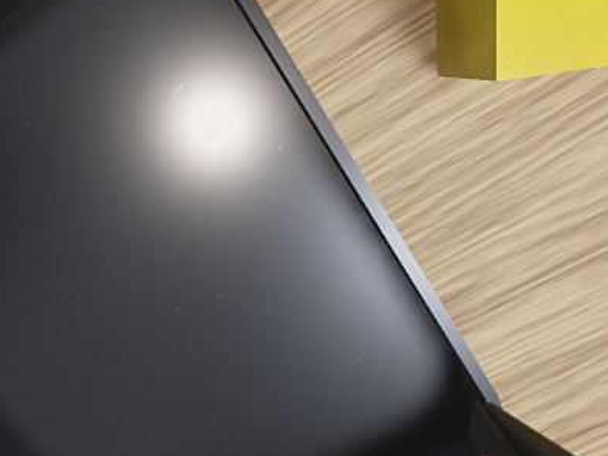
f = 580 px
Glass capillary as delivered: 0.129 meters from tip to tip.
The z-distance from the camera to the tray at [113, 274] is 0.264 meters.
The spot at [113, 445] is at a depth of 0.289 meters.
